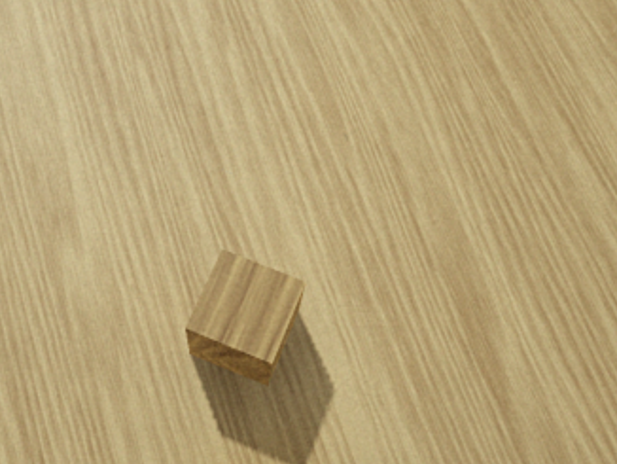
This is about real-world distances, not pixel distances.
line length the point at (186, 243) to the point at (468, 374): 10 cm
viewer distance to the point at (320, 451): 23 cm
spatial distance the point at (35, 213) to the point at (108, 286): 3.7 cm
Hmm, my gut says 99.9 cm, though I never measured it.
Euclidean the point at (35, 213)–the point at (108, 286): 3.7 cm
